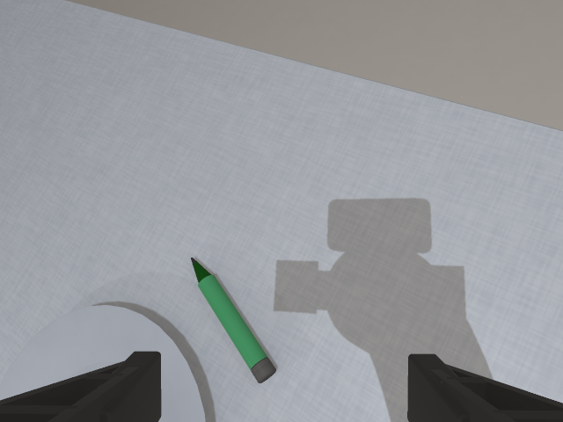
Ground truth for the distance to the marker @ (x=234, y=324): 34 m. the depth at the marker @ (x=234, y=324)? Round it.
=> 34 m can't be right. It looks like about 34 centimetres.
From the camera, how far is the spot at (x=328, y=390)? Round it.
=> 32 centimetres
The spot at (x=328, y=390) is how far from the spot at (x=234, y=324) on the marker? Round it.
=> 9 centimetres
